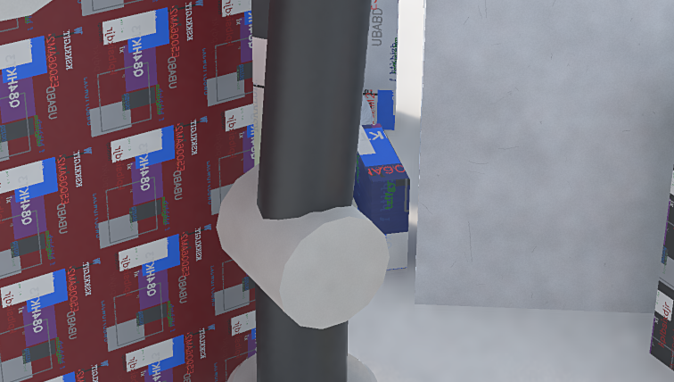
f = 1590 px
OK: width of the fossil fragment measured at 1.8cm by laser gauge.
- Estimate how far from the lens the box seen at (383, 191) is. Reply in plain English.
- The z-distance from the camera to the box seen at (383, 191) is 104.4cm.
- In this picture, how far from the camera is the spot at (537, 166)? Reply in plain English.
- The distance from the camera to the spot at (537, 166) is 98.5cm.
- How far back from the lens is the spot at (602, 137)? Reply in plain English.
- The scene depth at the spot at (602, 137) is 97.2cm.
